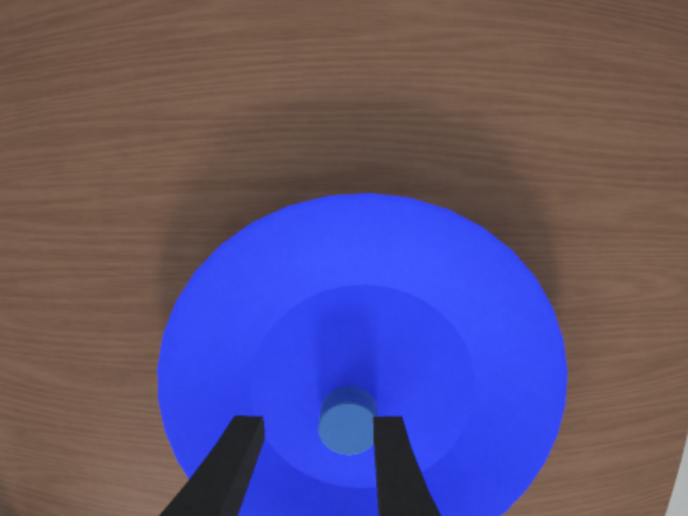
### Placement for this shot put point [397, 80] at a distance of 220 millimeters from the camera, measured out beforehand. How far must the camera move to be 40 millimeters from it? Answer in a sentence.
Going by the figure you gave, it's 180 millimeters.

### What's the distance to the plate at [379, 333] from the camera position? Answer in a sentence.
The camera depth at the plate at [379, 333] is 233 millimeters.

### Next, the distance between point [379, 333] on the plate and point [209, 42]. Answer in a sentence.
In the real scene, point [379, 333] on the plate and point [209, 42] are separated by 166 millimeters, point to point.

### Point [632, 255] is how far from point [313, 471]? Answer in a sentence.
A string stretched from point [313, 471] to point [632, 255] would measure 207 millimeters.

